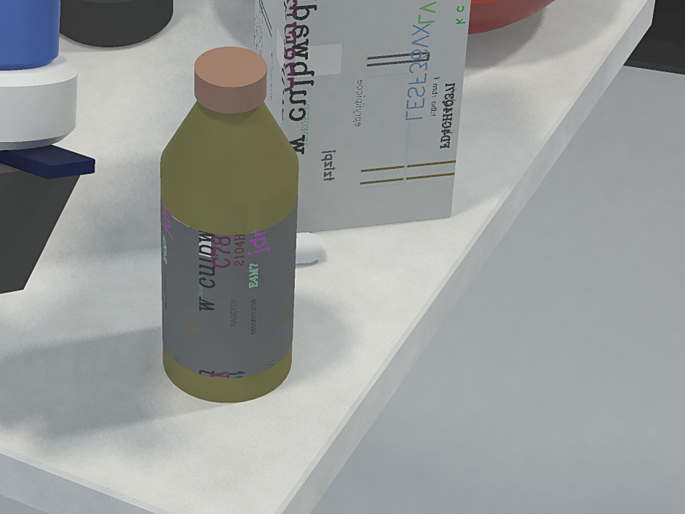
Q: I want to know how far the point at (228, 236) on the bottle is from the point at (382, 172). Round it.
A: Around 16 cm.
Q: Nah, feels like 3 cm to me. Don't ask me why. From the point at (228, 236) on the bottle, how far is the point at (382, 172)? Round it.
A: It's about 16 cm.
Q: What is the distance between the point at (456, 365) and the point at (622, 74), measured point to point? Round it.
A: About 61 cm, straight-line.
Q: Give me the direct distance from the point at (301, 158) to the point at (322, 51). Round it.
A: The distance is about 6 cm.
